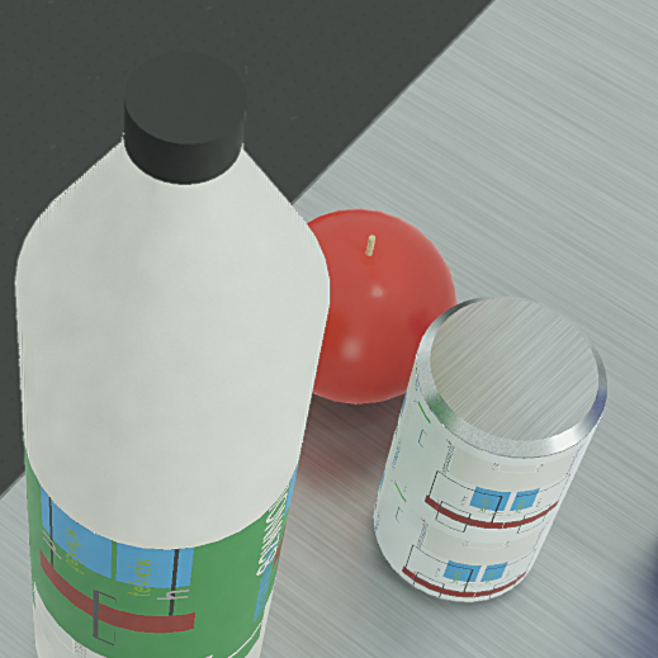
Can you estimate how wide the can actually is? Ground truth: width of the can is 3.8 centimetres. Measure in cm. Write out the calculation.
Physical size = 3.8 cm (from the question)
Answer: 3.8 cm
